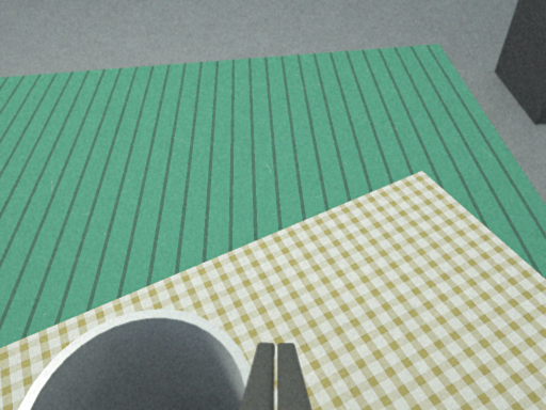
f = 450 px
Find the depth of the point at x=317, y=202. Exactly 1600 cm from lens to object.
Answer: I think there's been a mix-up: it looks like 29.7 cm, not 1600 cm.
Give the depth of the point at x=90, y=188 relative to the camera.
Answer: 31.8 cm
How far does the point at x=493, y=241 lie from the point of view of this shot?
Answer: 26.5 cm
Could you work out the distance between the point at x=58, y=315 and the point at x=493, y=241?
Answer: 25.3 cm
